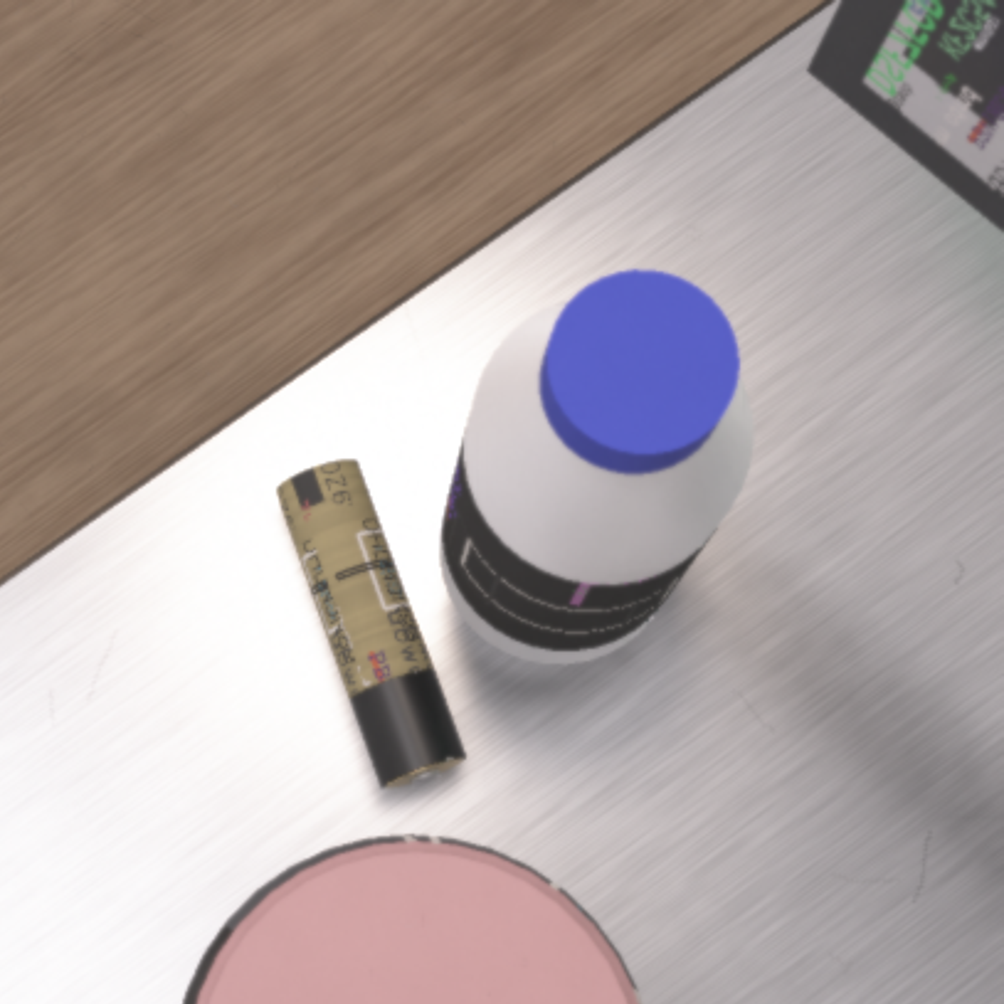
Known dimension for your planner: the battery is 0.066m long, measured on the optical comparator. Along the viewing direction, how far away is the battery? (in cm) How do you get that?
Physical size = 6.6 cm (your figure)
Opposite edges: (313, 468), (427, 781)
Size in the image = √((427 − 313)² + (781 − 468)²) = 333 px
Focal length ≈ 2610 px
Depth = focal length × physical size ÷ size in the image = 2610 × 6.6 ÷ 333 = 51.7 cm
